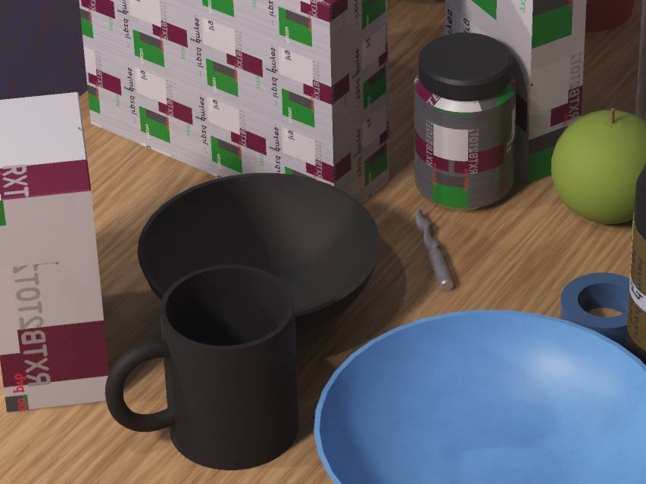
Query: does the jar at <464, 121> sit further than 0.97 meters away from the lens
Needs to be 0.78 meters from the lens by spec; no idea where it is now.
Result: yes
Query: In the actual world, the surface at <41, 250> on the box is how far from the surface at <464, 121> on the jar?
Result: Approximately 0.3 meters.
